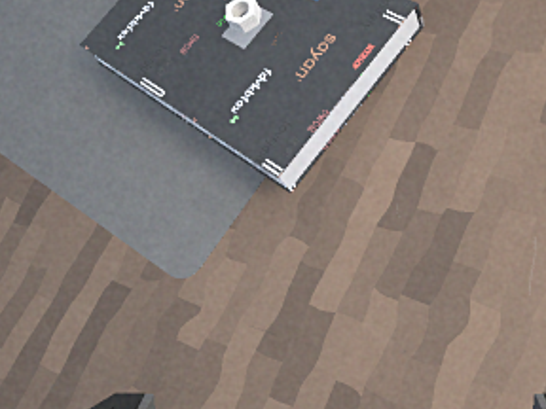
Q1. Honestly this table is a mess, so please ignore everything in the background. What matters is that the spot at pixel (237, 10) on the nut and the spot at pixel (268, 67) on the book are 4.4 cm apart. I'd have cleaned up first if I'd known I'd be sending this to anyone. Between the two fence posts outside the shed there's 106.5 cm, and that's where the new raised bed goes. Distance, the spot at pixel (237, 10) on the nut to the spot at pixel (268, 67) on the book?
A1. 4.4 cm

